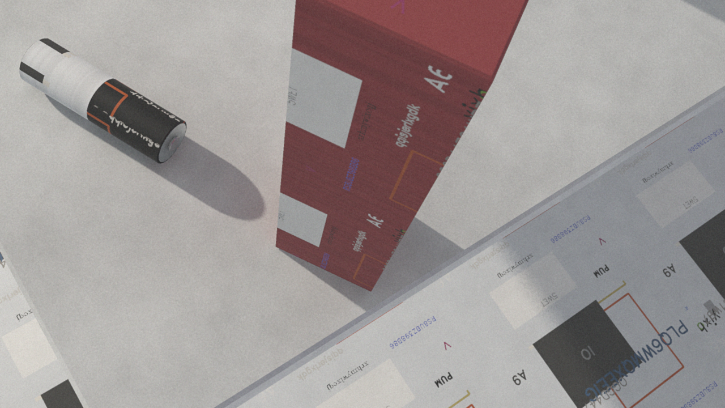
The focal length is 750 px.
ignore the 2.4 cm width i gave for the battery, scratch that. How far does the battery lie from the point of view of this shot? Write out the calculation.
Actual size ≈ 2.0 cm
Edge pixels: (89, 120), (114, 78)
Apparent size = √((114 − 89)² + (120 − 78)²) = 49 px
Distance = focal length × actual size ÷ apparent size = 750 × 2.0 ÷ 49 = 30.6 cm
